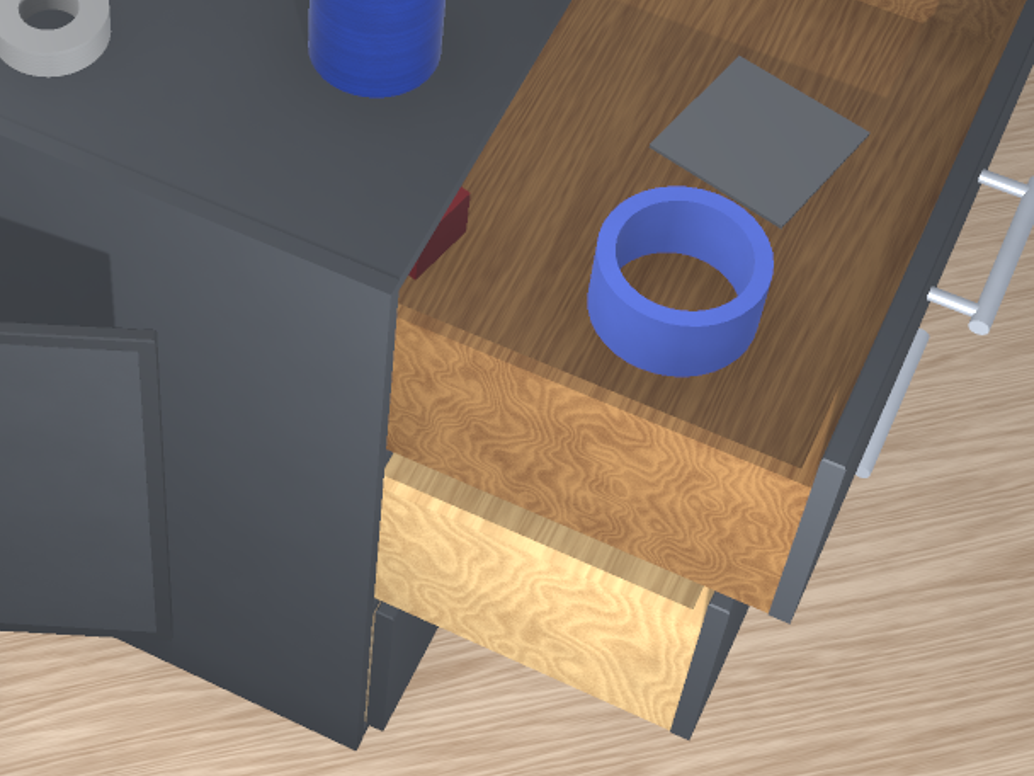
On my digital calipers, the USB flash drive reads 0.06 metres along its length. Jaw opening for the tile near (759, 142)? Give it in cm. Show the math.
Distance ≈ 145.5 cm
Edge pixels: (695, 100), (825, 180)
Apparent span = √((825 − 695)² + (180 − 100)²) = 153 px
Focal length ≈ 2460 px
Physical span = distance × apparent span ÷ focal length = 145.5 × 153 ÷ 2460 = 9.0 cm
